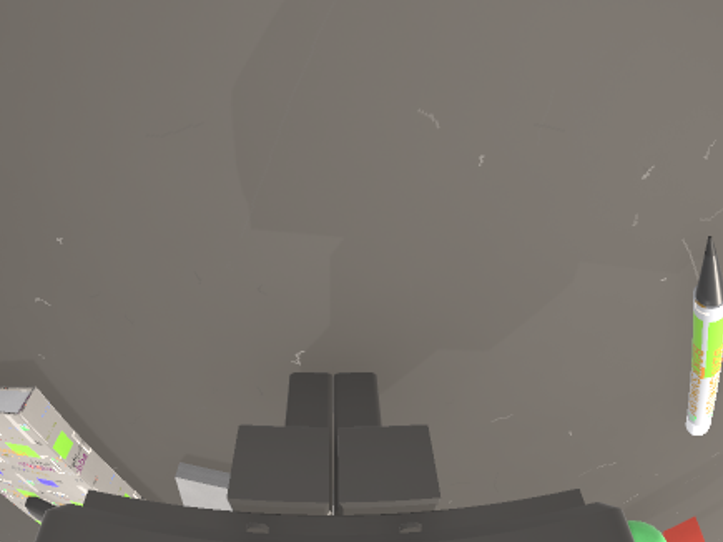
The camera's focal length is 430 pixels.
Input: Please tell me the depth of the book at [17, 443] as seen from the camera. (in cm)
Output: 14.7
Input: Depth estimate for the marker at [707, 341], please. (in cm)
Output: 11.2
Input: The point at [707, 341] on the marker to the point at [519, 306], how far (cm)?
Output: 7.5
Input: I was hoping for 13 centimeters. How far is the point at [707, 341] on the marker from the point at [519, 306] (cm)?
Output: 7.5
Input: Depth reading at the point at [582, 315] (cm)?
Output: 11.9
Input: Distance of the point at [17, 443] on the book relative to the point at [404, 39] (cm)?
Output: 22.9
